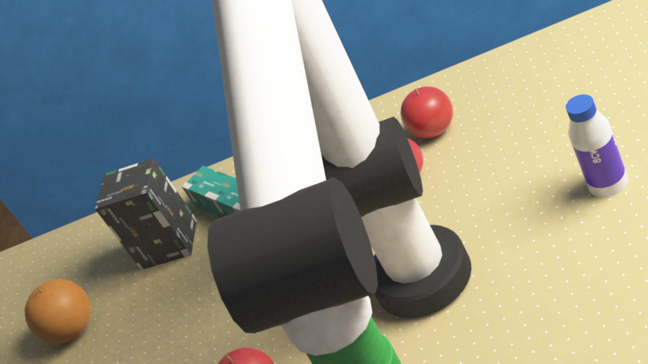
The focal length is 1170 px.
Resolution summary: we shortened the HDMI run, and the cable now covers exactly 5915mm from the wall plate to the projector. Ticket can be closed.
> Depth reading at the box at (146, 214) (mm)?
1478
